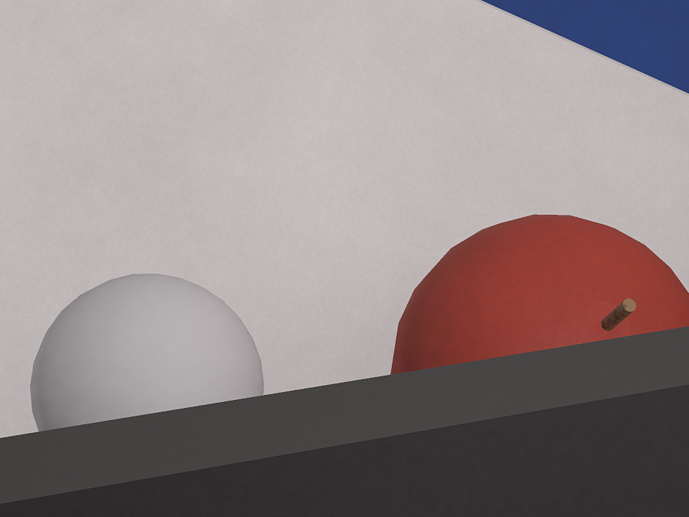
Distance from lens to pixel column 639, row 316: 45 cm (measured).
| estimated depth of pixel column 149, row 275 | 45.3 cm |
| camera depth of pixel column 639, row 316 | 45 cm |
